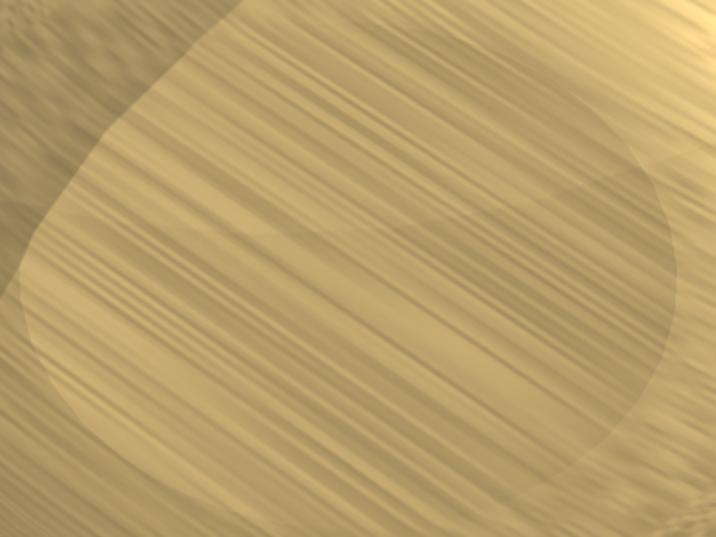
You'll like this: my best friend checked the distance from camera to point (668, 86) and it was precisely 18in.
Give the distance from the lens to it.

Point (668, 86) sits 18in from the camera.

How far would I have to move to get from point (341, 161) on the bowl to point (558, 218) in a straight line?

The straight-line distance between point (341, 161) on the bowl and point (558, 218) is 1in.

